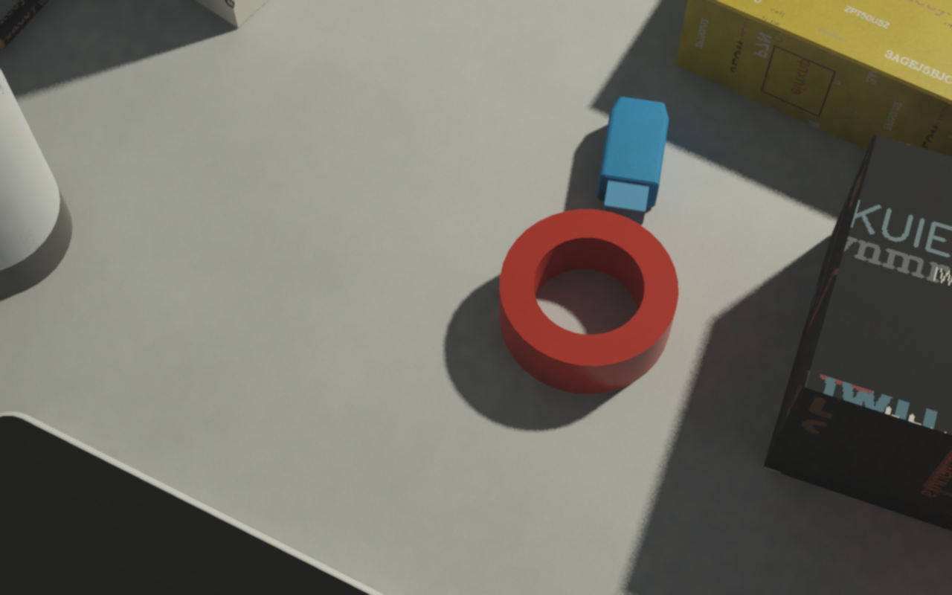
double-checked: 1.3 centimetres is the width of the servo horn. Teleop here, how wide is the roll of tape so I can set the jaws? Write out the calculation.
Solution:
Depth ≈ 39.6 cm
Endpoints: (499, 298), (676, 305)
Apparent size = sqrt((676 - 499)^2 + (305 - 298)^2) = 177 px
Focal length ≈ 1390 px
Real size = depth * apparent size / focal length = 39.6 * 177 / 1390 = 5.0 cm
